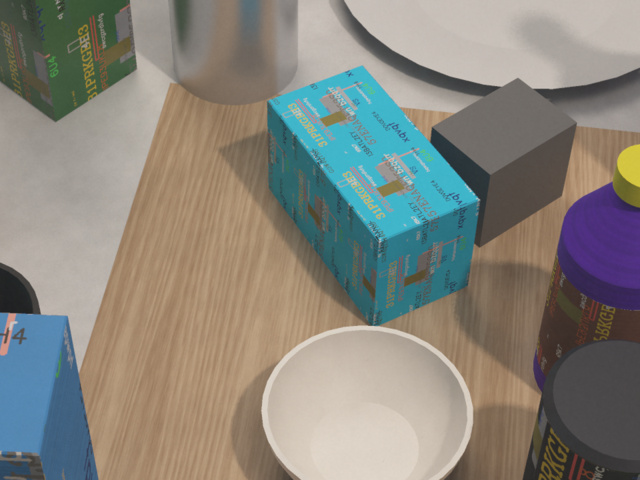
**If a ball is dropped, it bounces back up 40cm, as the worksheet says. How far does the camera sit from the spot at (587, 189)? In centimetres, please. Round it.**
89cm

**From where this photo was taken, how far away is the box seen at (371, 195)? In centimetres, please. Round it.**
78cm

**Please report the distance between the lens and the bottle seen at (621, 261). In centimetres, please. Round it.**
68cm

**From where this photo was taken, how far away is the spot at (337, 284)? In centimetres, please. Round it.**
83cm

